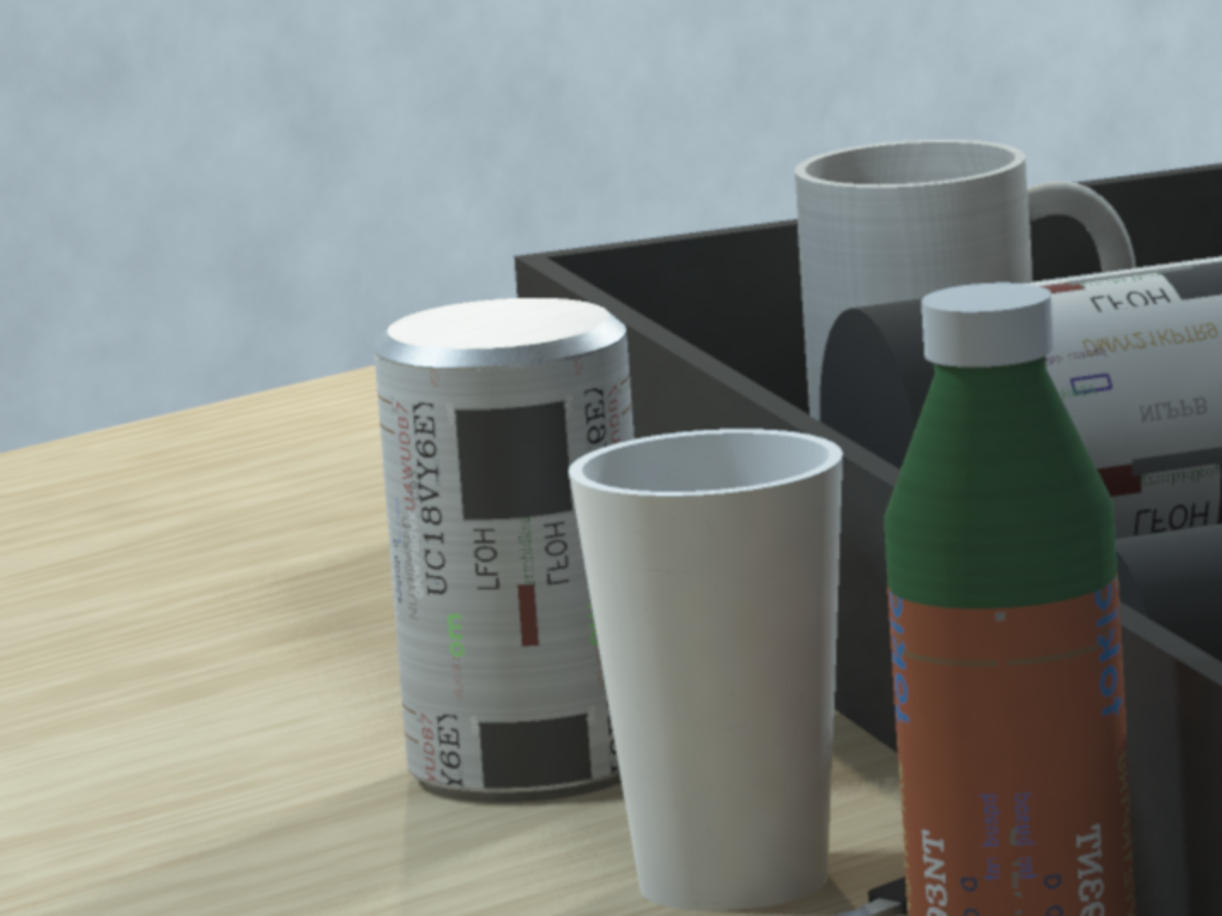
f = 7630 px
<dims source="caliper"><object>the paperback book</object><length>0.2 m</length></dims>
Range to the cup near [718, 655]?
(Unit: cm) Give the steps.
True size ≈ 12.2 cm
Endpoints: (705, 431), (705, 910)
Size in the image = 910 - 431 = 479 px
Distance from the camera = focal length × true size / size in the image = 7630 × 12.2 / 479 = 194.3 cm
